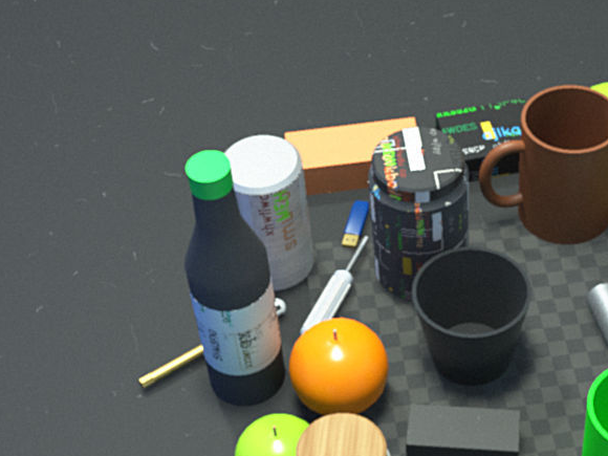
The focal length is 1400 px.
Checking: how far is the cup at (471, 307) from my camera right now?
around 1107 millimeters
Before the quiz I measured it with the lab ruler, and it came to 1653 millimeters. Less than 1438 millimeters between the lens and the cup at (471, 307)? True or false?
false
